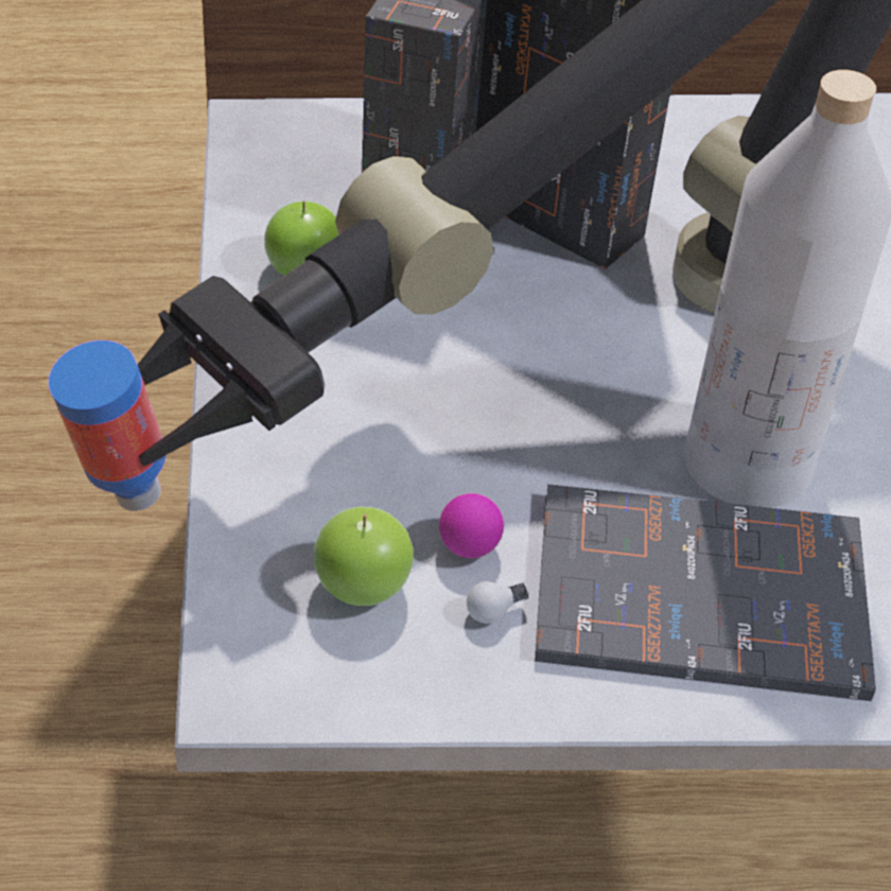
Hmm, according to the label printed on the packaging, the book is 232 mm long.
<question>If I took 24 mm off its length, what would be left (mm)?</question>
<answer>208 mm</answer>
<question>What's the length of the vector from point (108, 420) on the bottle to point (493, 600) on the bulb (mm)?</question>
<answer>About 302 mm</answer>
